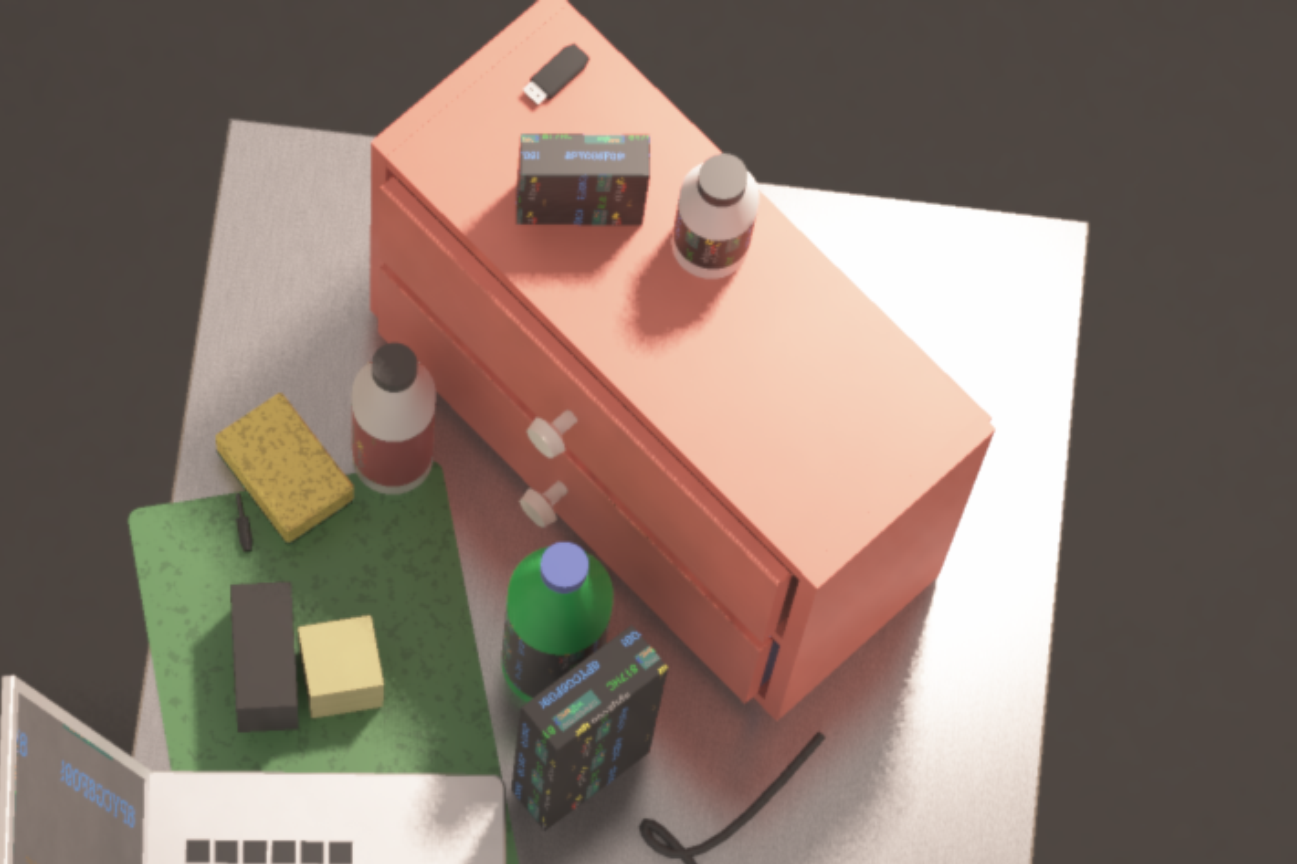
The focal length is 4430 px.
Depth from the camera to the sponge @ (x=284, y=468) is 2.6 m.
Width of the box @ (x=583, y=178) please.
0.07 m
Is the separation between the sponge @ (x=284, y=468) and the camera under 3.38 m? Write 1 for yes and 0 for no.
1
